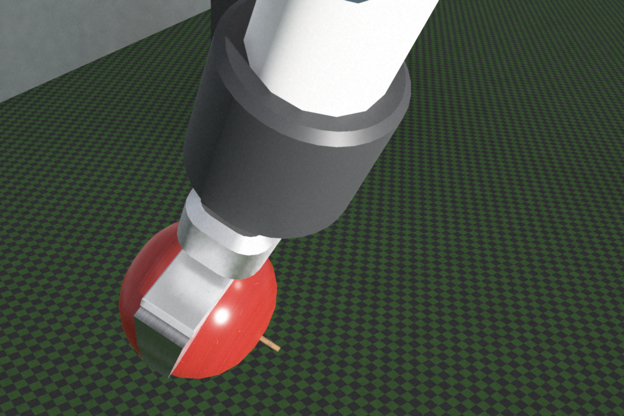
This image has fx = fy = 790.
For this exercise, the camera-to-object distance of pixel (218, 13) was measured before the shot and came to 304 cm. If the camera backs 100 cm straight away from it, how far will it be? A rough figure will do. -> 404 cm
